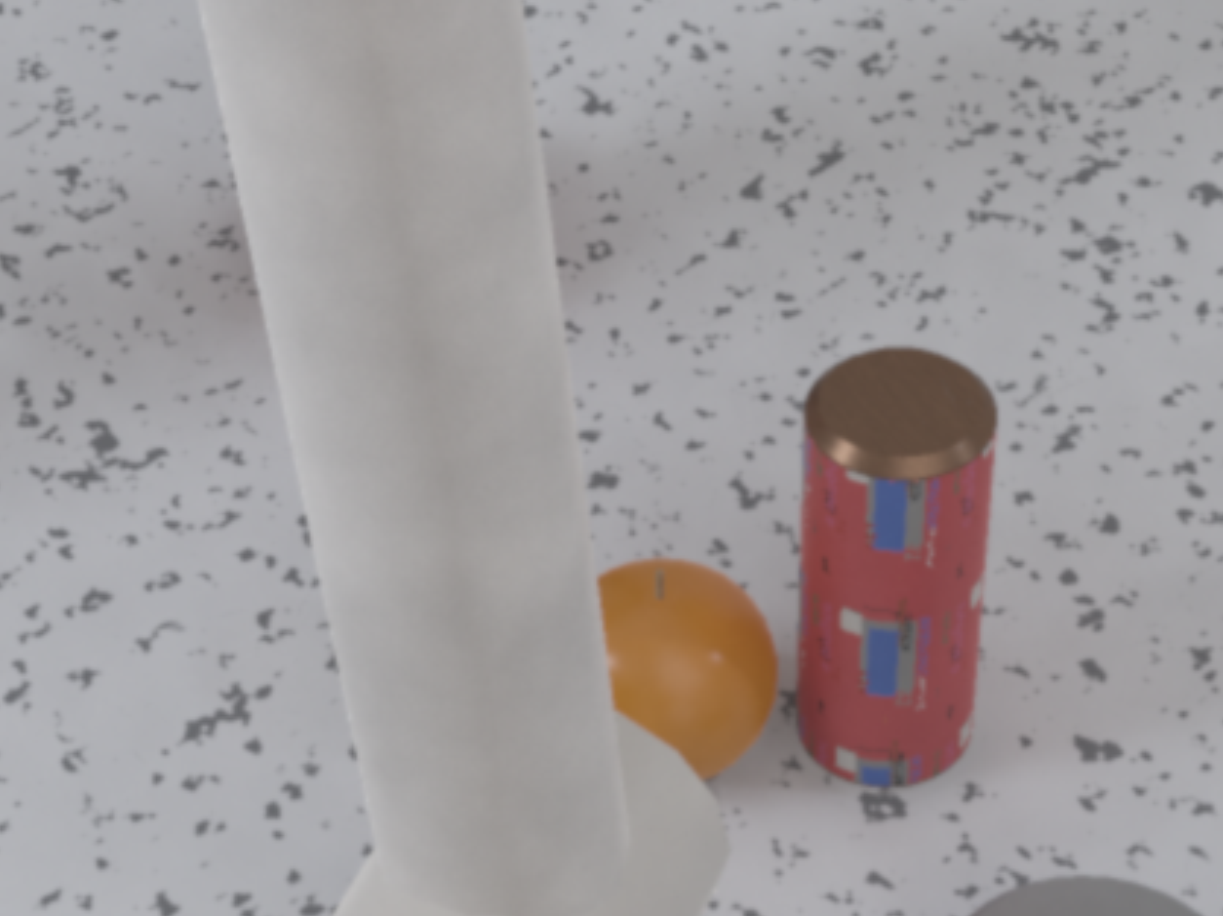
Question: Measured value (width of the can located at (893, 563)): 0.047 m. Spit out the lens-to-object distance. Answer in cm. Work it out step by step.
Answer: True size = 4.7 cm (from the question)
Opposite edges: (799, 564), (983, 568)
Apparent size = √((983 - 799)² + (568 - 564)²) = 184 px
Focal length ≈ 3330 px
Distance from the camera = focal length × true size / apparent size = 3330 × 4.7 / 184 = 85.1 cm
